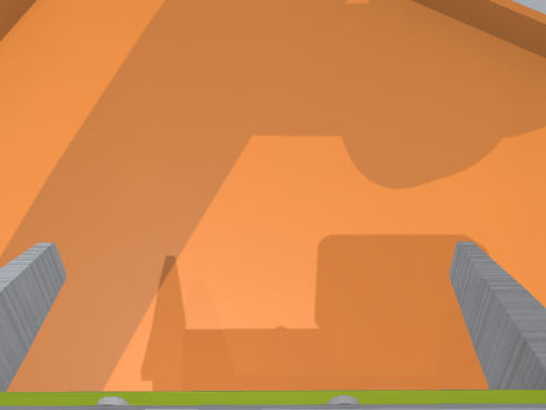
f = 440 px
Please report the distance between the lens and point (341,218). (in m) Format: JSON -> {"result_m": 0.181}
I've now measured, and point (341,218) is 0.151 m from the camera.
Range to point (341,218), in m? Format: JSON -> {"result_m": 0.151}
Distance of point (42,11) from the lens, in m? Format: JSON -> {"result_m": 0.184}
